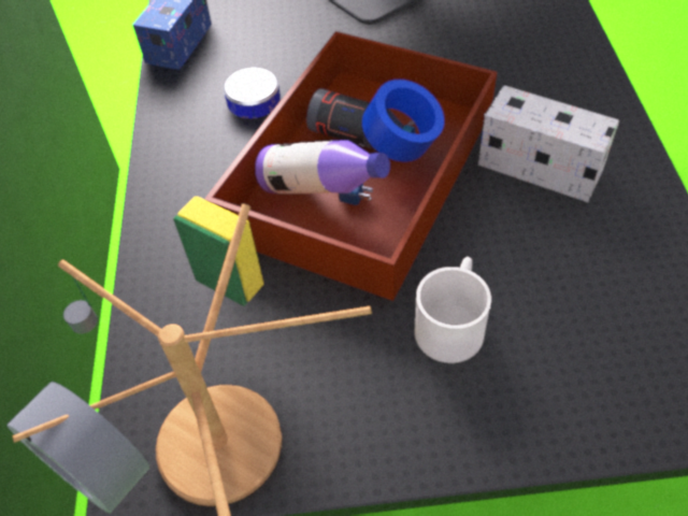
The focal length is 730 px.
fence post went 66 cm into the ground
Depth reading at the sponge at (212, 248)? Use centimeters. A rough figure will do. roughly 75 cm
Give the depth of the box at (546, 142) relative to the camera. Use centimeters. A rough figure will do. roughly 95 cm
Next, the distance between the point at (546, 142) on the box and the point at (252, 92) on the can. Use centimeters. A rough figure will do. roughly 45 cm
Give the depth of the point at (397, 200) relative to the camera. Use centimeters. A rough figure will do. roughly 101 cm
